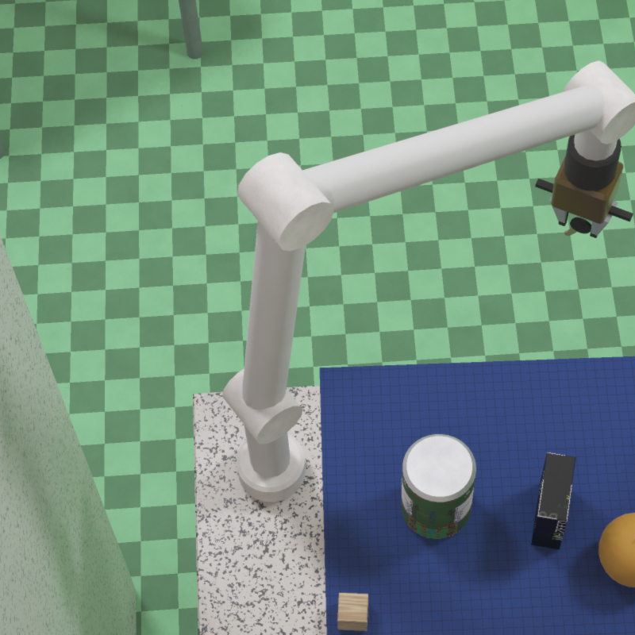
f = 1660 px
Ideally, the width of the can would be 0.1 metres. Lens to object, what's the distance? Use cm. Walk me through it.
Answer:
Actual size ≈ 7.1 cm
Endpoints: (401, 484), (473, 488)
Size in the image = √((473 − 401)² + (488 − 484)²) = 72 px
Distance from the camera = focal length × actual size / size in the image = 1660 × 7.1 / 72 = 163.7 cm
